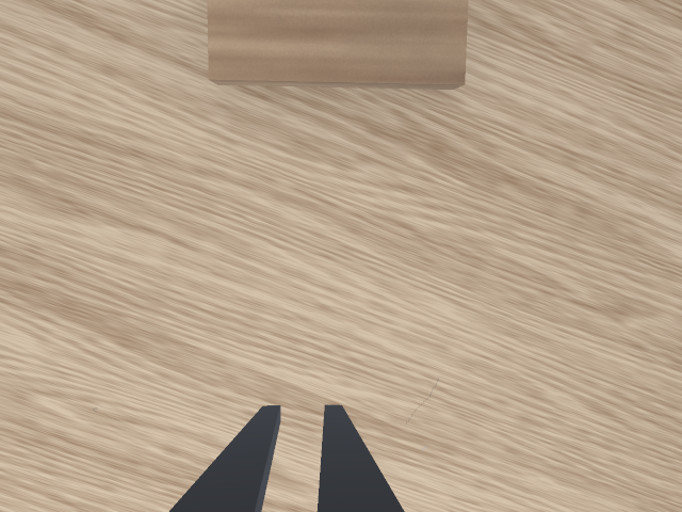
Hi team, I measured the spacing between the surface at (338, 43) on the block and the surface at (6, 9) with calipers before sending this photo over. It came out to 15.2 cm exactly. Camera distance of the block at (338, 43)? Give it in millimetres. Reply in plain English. Seen from the camera, the block at (338, 43) lies at a depth of 290 mm.
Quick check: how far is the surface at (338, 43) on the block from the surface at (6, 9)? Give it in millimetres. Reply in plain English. The distance from the surface at (338, 43) on the block to the surface at (6, 9) is 152 mm.
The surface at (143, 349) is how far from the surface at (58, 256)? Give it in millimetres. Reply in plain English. Taking depth into account, the surface at (58, 256) and the surface at (143, 349) are 60 mm apart.
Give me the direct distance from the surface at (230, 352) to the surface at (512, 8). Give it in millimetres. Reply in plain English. In the real scene, the surface at (230, 352) and the surface at (512, 8) are separated by 211 mm, point to point.
